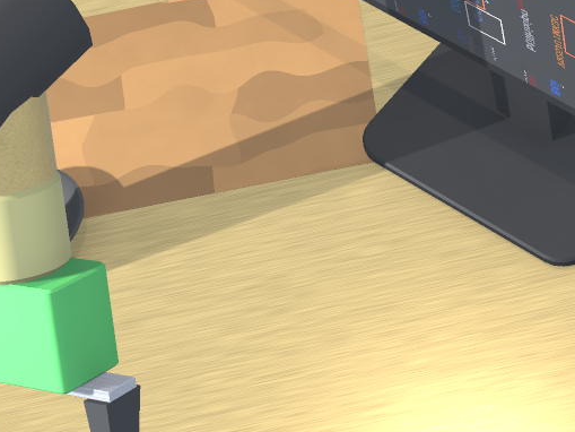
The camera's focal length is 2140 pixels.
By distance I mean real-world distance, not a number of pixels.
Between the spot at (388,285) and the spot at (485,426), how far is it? Around 0.15 m.
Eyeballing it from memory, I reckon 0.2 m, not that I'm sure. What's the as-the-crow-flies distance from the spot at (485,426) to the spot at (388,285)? Roughly 0.15 m in a straight line.
